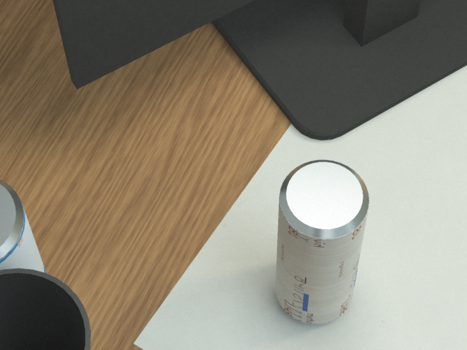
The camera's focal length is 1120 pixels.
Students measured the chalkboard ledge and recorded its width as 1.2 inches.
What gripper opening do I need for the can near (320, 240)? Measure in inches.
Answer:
2
